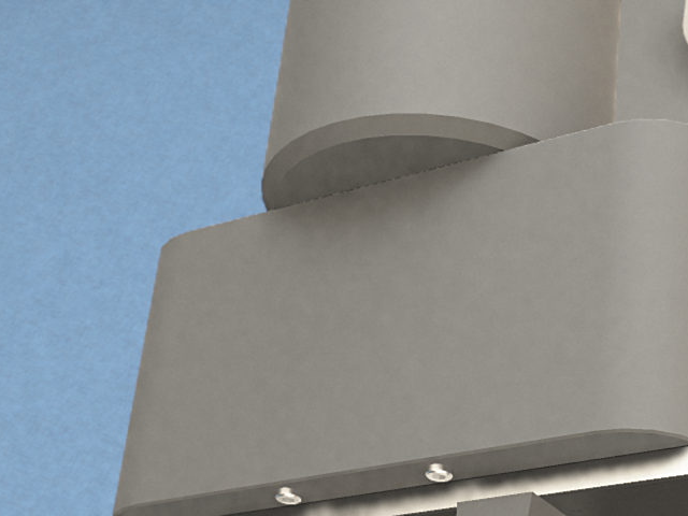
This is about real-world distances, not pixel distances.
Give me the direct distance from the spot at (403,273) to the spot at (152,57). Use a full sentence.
A straight line from the spot at (403,273) to the spot at (152,57) would be 229.1 cm long.
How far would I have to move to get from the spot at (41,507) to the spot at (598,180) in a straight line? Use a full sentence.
The segment joining the spot at (41,507) and the spot at (598,180) has a length of 174.1 cm.
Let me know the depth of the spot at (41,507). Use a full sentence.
The spot at (41,507) sits 202.9 cm from the camera.
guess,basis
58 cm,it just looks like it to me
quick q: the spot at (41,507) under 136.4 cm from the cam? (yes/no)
No.
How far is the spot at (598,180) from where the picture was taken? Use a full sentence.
Measured from the camera, the spot at (598,180) is 35 cm away.
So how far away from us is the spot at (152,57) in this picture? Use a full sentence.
The depth at the spot at (152,57) is 262.5 cm.
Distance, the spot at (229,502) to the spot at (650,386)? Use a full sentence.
A straight line from the spot at (229,502) to the spot at (650,386) would be 9.2 cm long.
